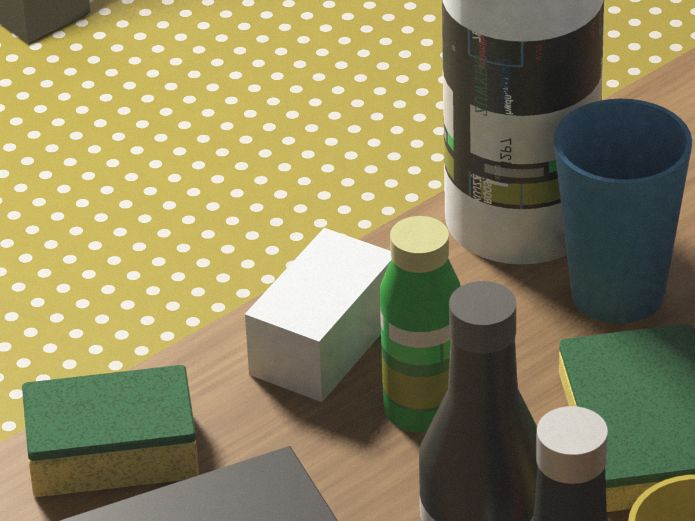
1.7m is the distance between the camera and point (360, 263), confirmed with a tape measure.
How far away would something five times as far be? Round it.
8.5m

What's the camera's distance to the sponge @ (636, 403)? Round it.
1.6m

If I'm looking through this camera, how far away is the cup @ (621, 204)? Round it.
1.7m

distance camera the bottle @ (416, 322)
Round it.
1.6m

